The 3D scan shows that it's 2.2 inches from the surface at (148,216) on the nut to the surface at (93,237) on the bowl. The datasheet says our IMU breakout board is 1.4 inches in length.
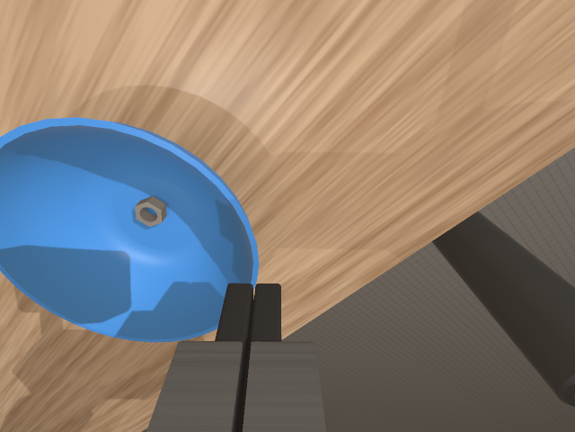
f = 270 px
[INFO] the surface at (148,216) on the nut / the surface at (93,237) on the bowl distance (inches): 2.2
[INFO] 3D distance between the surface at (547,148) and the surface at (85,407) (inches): 25.9
